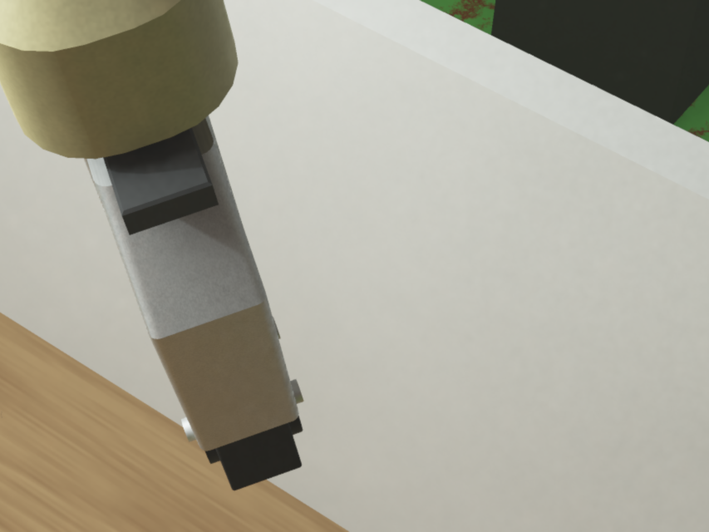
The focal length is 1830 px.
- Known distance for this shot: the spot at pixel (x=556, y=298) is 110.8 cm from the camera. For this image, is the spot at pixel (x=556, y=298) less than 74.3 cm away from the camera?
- no
